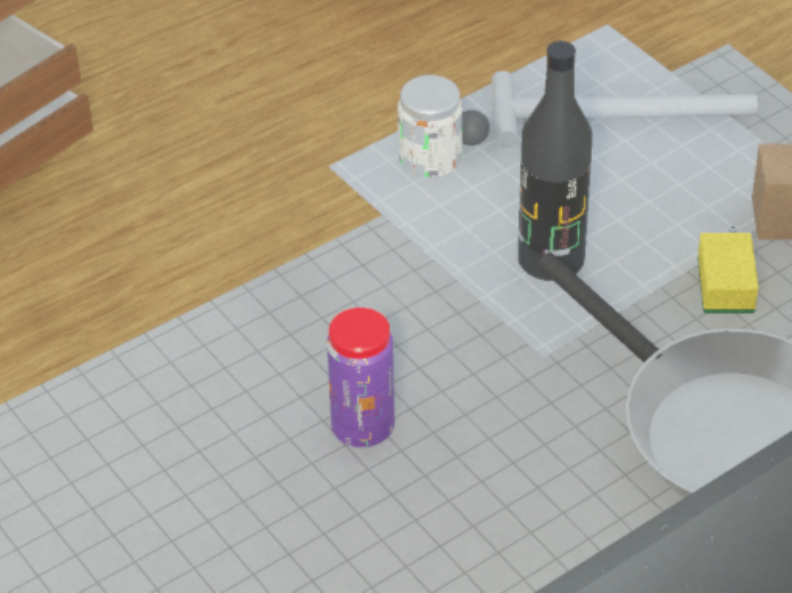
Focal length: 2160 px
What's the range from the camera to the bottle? 2.29 metres.
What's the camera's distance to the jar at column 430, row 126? 2.46 metres.
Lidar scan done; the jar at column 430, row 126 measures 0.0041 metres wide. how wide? It looks closer to 0.07 metres, so I'd double-check that 0.0041 metres.
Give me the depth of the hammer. 2.6 metres.
